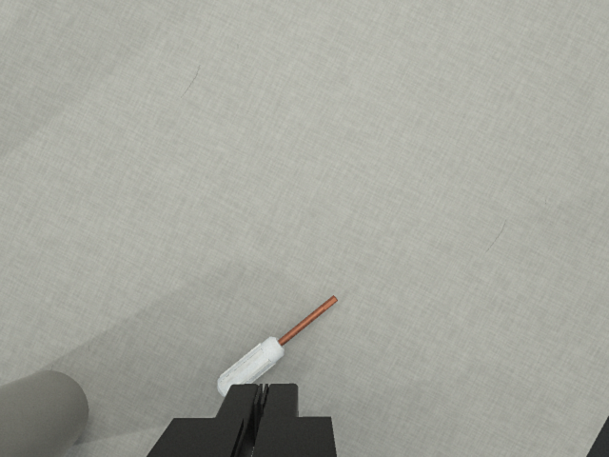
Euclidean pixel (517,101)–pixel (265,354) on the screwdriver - 22.6 cm.
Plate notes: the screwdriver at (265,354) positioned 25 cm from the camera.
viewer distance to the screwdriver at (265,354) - 25 cm.
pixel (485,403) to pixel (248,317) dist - 17.6 cm.
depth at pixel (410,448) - 26.5 cm.
